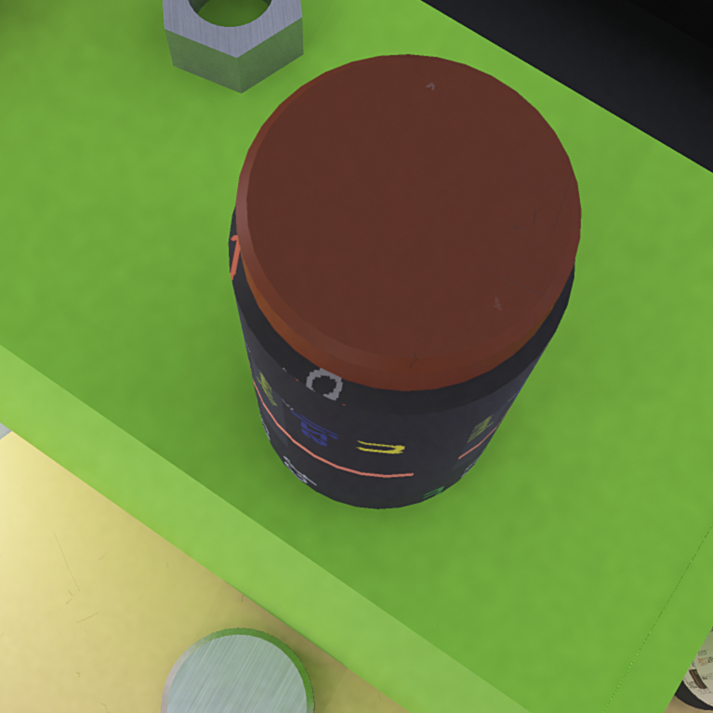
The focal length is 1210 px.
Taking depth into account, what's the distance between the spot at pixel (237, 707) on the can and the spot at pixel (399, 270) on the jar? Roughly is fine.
about 52 cm
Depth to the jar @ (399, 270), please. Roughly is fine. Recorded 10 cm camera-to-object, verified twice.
10 cm
